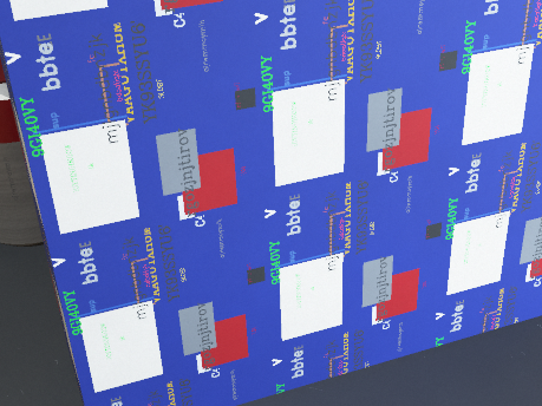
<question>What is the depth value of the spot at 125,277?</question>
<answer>About 29.6 cm</answer>
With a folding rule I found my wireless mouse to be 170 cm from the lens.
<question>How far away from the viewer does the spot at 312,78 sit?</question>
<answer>About 27.9 cm</answer>
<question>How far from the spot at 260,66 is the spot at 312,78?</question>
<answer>About 1.7 cm</answer>
